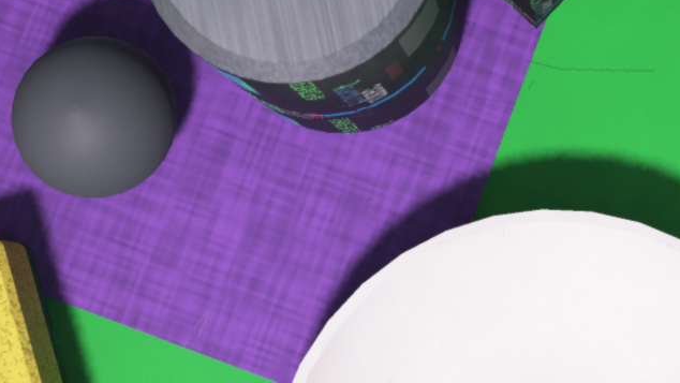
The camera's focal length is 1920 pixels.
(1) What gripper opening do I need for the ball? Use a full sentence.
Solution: For the ball, the width is 4 cm.
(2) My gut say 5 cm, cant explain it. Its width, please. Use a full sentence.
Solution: The ball has a width of 4 cm.
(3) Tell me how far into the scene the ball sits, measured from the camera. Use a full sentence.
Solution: The range from the camera to the ball is 49 cm.
